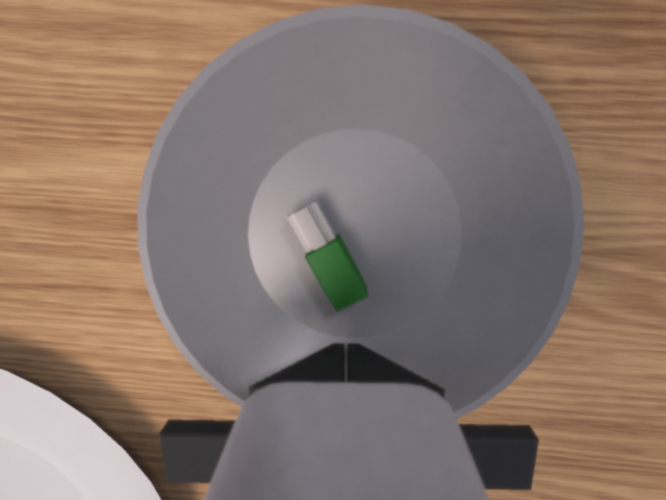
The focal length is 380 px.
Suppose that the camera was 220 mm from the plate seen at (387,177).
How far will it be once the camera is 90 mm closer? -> It works out to 130 mm.
